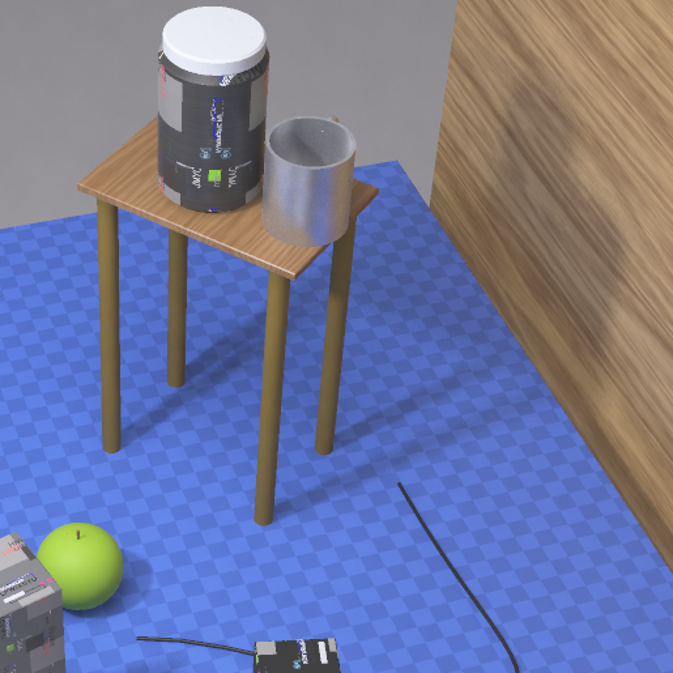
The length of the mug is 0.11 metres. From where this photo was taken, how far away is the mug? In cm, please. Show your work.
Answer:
Actual size = 11.0 cm (given)
Opposite edges: (304, 246), (311, 117)
Size in pixels = √((311 - 304)² + (246 - 117)²) = 129 px
Focal length ≈ 1840 px
Depth = focal length · actual size / size in pixels = 1840 · 11.0 / 129 = 156.9 cm
